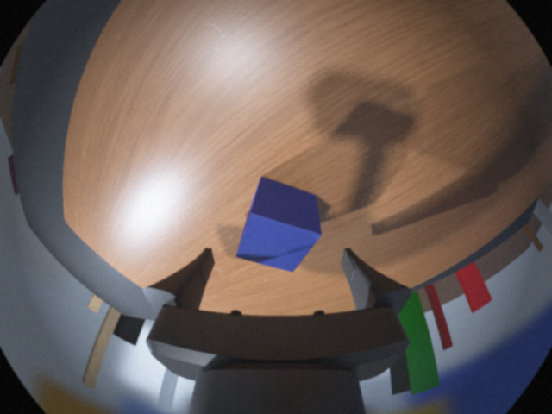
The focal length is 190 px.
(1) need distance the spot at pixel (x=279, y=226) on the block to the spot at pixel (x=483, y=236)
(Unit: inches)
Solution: About 9.8 inches.
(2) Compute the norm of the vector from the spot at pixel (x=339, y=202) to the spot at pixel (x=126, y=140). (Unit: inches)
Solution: About 6 inches.
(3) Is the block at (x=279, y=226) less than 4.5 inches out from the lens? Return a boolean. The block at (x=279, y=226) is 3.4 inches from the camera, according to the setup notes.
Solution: True.
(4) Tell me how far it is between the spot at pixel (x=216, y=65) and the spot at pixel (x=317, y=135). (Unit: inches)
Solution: About 2.5 inches.
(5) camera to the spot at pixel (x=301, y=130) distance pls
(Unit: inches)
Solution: About 3.7 inches.
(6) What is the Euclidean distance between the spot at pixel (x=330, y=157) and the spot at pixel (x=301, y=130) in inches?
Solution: About 0.9 inches.
